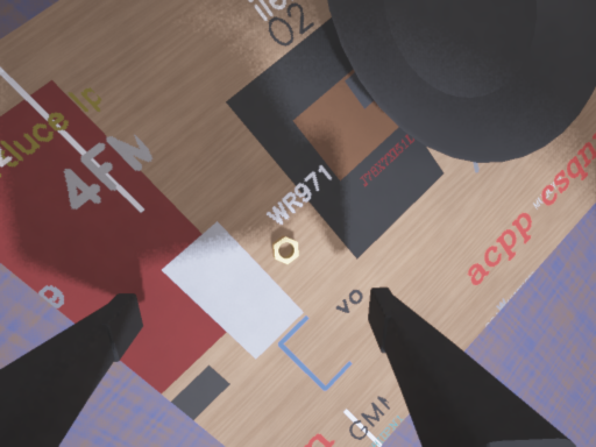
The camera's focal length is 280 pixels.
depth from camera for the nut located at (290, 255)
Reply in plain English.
The depth is 0.154 m.
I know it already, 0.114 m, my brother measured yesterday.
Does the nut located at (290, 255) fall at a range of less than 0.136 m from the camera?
yes
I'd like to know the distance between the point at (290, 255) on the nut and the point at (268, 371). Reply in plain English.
I get 0.05 m.
